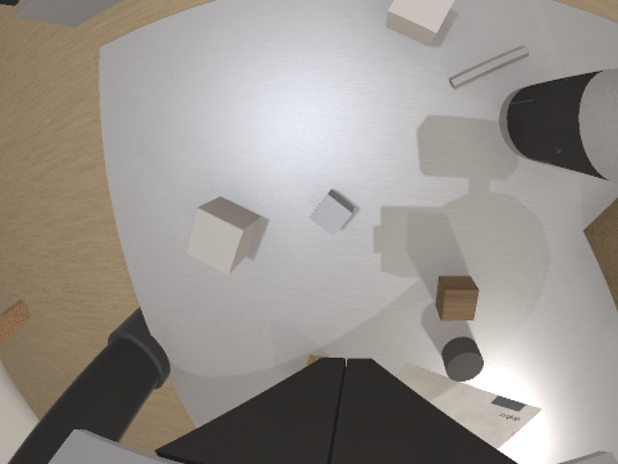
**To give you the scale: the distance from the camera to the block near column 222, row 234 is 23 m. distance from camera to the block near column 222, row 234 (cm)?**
I think there's been a mix-up: it looks like 22.7 centimeters, not 23 m.

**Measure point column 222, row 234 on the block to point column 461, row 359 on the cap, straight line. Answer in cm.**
22.6 centimeters

